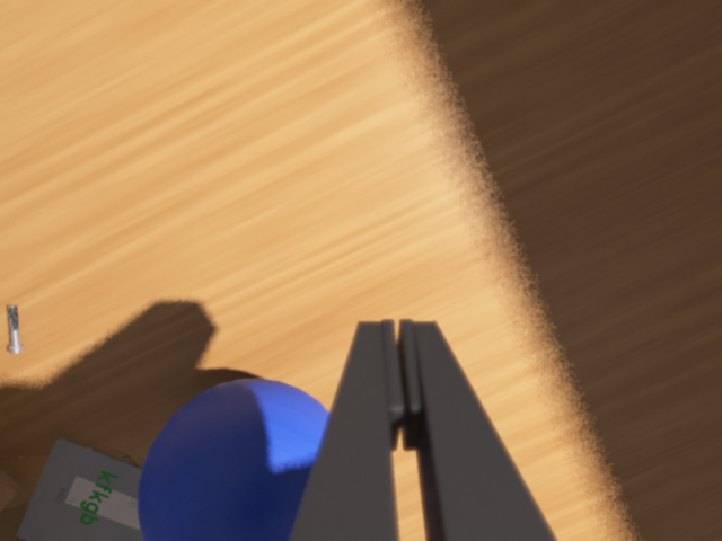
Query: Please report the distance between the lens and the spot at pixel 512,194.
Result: roughly 18 cm
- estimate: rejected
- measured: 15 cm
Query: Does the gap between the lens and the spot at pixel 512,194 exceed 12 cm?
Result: yes
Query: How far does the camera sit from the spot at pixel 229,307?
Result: roughly 15 cm
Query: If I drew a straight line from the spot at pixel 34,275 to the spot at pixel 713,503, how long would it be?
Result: roughly 24 cm
